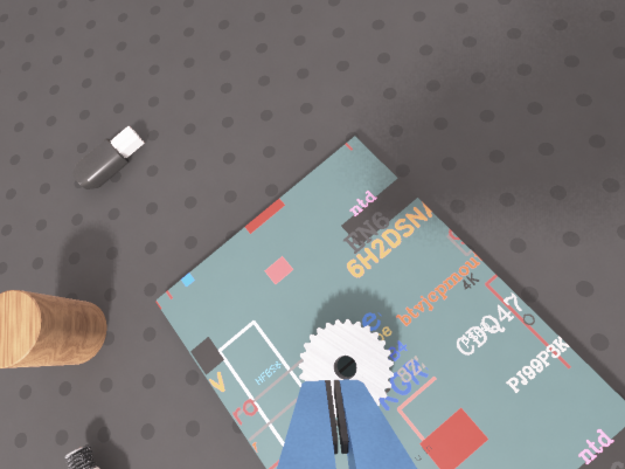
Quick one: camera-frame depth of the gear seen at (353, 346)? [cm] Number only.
16.8
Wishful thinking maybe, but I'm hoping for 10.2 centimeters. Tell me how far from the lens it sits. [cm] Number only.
16.8
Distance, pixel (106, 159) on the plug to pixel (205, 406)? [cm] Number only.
15.5
